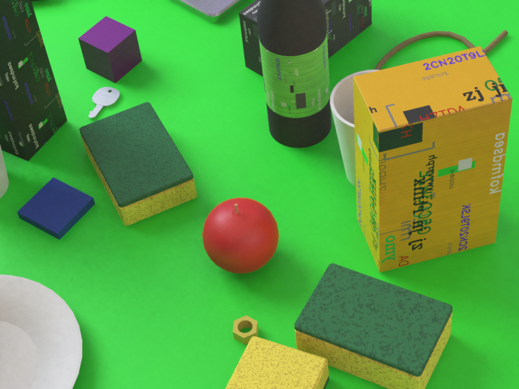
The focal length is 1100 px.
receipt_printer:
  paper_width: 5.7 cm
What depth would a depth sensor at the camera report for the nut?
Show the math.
Actual span ≈ 2.0 cm
Edges: (233, 328), (258, 331)
Apparent span = √((258 − 233)² + (331 − 328)²) = 25 px
Depth = focal length × actual span ÷ apparent span = 1100 × 2.0 ÷ 25 = 88.0 cm
